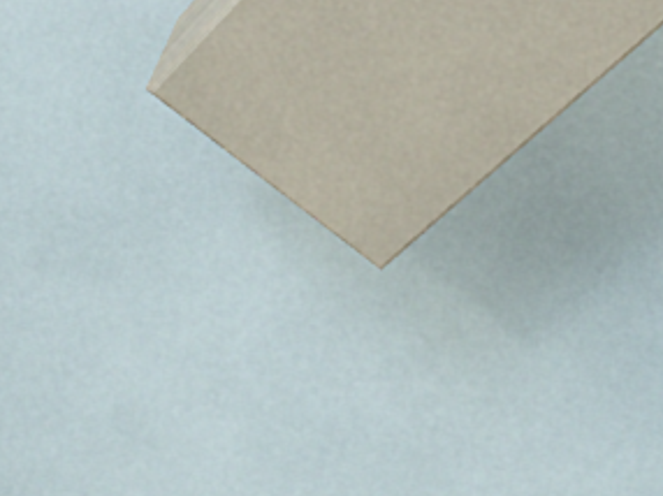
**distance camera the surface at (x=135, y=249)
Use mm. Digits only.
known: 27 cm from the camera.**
270

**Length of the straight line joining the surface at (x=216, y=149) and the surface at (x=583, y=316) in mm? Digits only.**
79

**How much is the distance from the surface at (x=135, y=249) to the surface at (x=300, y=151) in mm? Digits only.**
62

